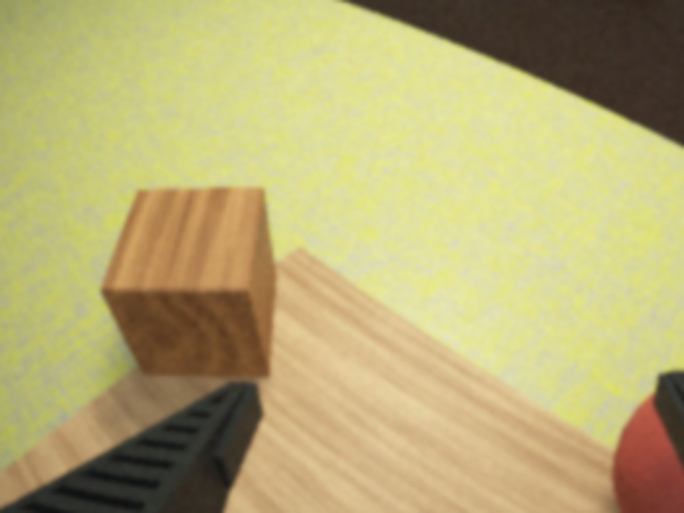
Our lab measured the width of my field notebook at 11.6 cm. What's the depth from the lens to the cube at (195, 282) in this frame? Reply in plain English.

15.4 cm, roughly.

